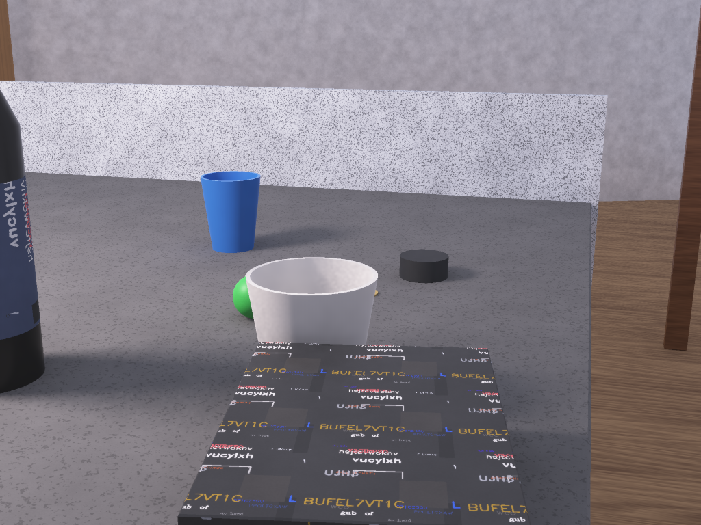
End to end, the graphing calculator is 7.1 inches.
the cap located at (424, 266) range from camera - 34 inches
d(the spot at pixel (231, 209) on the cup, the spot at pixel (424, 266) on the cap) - 9.4 inches
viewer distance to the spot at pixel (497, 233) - 42.2 inches
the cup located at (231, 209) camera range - 37.7 inches
